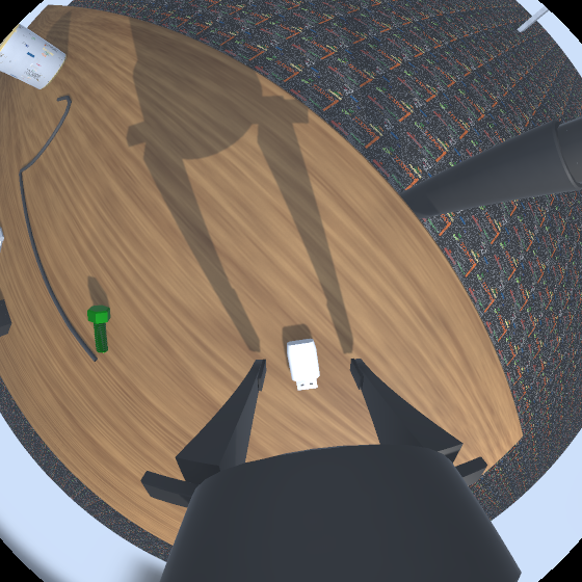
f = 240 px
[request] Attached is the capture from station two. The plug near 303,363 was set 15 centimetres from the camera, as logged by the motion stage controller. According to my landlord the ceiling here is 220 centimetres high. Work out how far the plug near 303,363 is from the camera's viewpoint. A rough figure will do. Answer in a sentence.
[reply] The distance from the camera to the plug near 303,363 is 15 centimetres.
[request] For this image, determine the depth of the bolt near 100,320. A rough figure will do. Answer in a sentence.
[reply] The z-distance from the camera to the bolt near 100,320 is 14 centimetres.
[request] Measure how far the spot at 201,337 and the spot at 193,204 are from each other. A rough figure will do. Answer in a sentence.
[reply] The Euclidean distance from the spot at 201,337 to the spot at 193,204 measures 9 centimetres.
